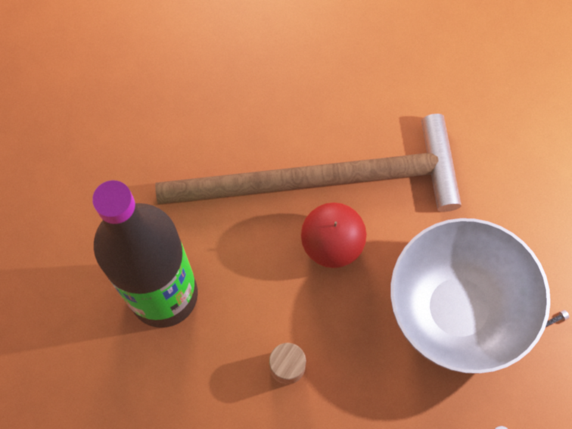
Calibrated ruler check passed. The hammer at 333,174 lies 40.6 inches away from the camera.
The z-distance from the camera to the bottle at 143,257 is 31 inches.
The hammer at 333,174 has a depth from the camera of 40.6 inches.
